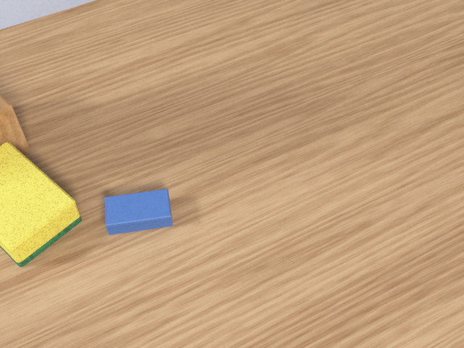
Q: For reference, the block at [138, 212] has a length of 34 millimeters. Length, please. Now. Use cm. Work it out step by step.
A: Physical span ≈ 3.4 cm (your figure)
No estimate is needed, so the answer is 3.4 cm.
